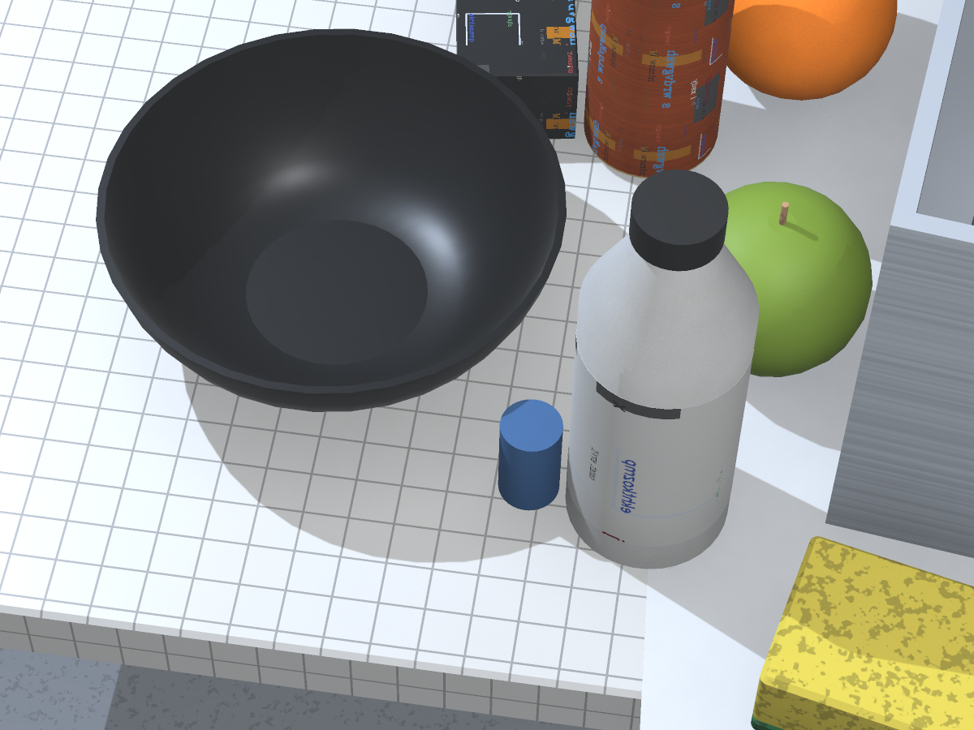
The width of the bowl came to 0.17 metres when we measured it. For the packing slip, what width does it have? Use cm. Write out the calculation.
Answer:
True size = 17.0 cm, as given
There's nothing to calculate: the width is 17.0 cm.
